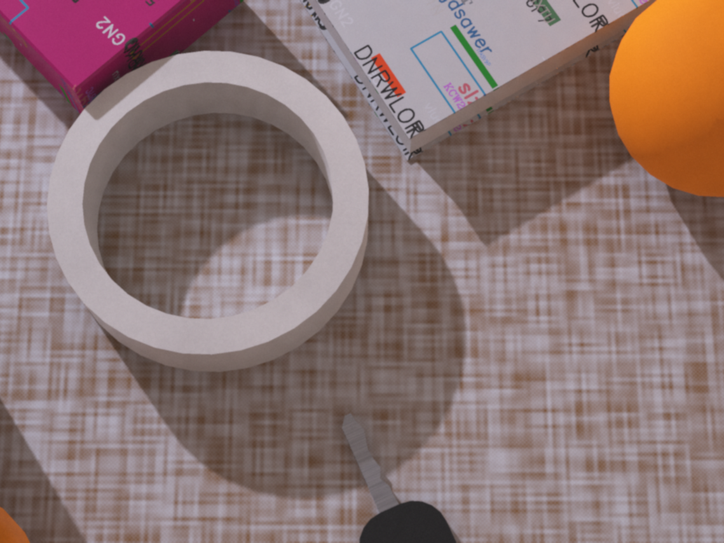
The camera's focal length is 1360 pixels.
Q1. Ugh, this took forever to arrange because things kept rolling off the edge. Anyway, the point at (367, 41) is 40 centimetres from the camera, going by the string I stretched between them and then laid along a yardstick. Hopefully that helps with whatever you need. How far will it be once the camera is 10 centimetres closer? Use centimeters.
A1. It works out to 30 centimetres.

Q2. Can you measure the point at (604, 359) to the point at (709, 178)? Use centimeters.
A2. Straight line: 6 centimetres.

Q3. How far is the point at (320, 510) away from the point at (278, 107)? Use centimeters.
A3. It comes to 11.6 centimetres.

